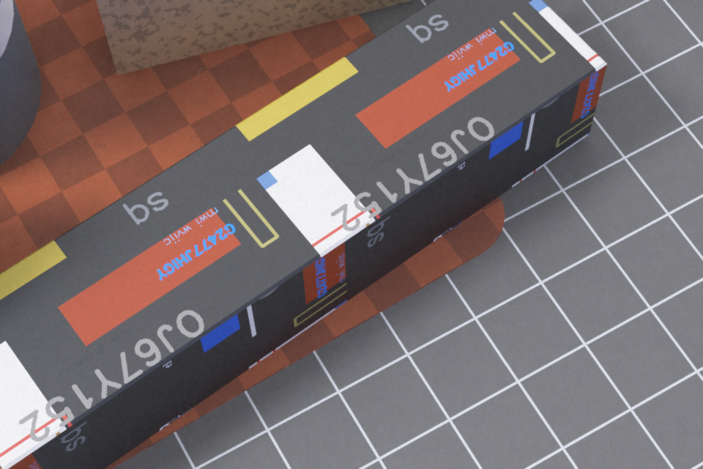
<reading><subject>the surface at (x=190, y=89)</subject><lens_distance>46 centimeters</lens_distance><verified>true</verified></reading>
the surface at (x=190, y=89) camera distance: 46 centimeters.
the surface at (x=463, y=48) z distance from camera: 41.7 centimeters.
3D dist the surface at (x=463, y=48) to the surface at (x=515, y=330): 8.5 centimeters.
